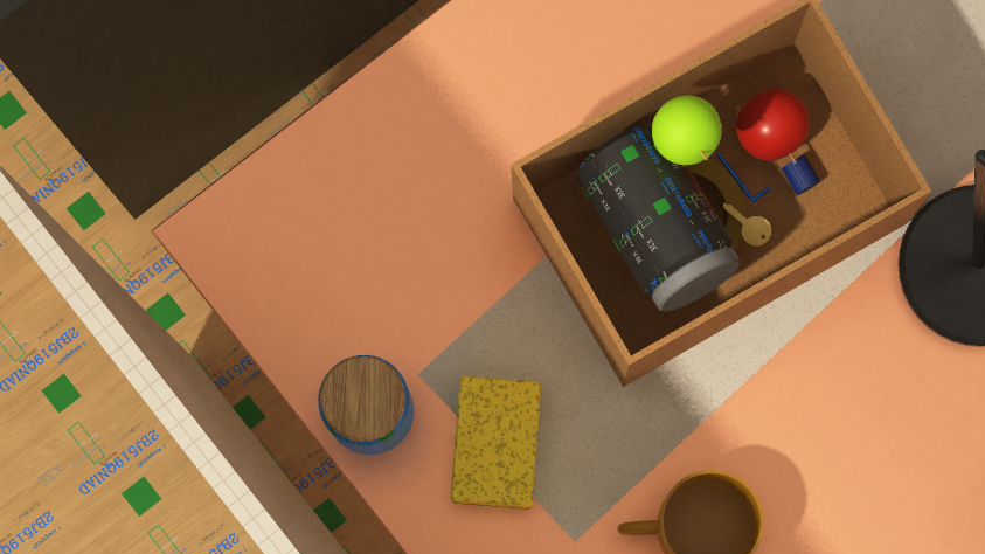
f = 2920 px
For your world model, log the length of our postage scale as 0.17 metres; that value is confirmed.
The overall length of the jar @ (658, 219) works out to 0.16 metres.
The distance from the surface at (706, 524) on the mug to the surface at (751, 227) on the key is 0.27 metres.
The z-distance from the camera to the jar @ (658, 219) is 2.51 metres.
